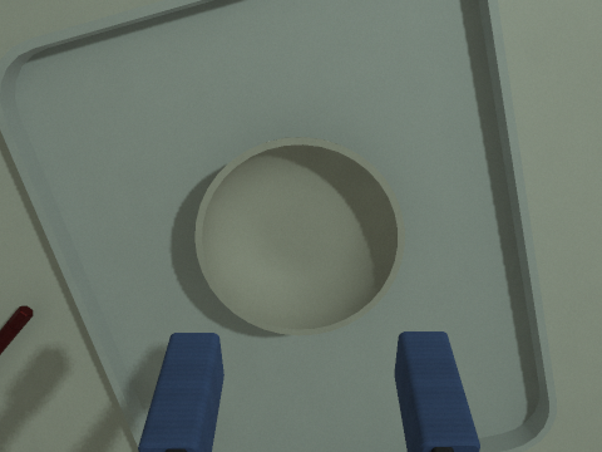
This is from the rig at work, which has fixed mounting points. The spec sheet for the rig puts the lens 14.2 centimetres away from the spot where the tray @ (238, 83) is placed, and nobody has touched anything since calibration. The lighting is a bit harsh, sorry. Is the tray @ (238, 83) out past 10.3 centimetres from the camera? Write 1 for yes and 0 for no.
1
